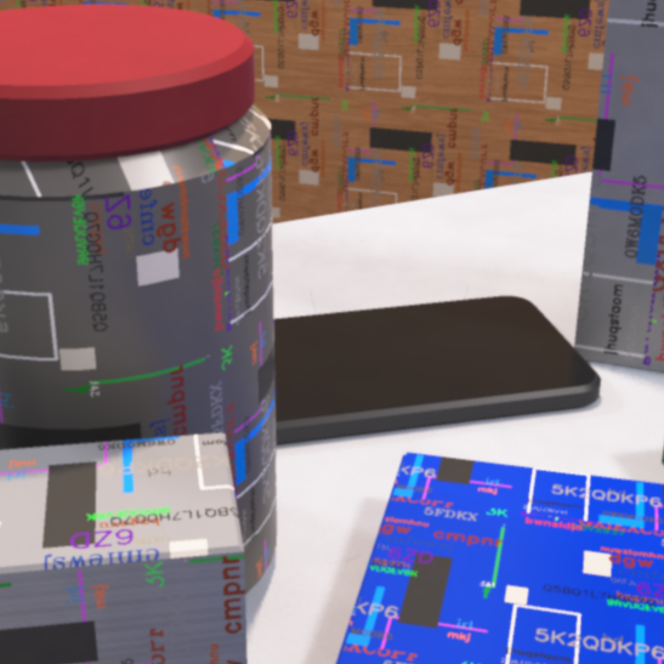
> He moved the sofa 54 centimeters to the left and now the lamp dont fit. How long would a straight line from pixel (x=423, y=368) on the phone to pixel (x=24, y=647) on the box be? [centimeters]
20.5 cm
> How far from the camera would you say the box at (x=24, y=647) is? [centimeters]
21.5 cm
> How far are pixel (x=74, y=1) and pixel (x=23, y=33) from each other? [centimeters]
281.9 cm
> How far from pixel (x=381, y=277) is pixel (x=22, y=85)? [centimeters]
26.6 cm
